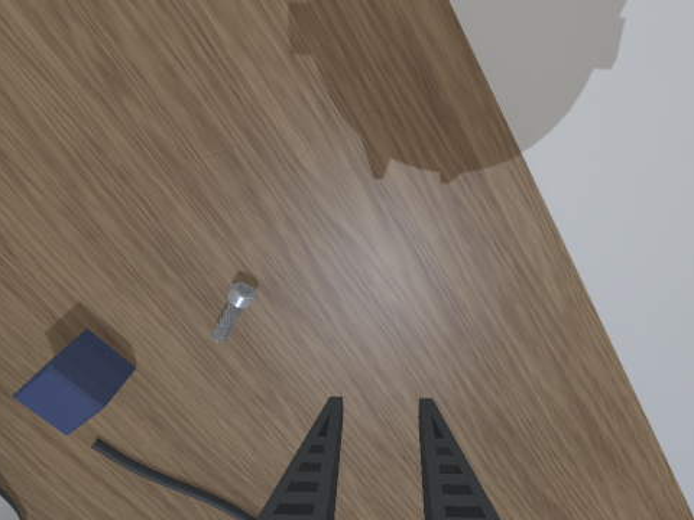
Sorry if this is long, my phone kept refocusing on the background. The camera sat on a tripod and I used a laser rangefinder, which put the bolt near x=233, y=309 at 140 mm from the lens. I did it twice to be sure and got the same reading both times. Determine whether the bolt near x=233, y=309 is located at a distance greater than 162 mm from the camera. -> no
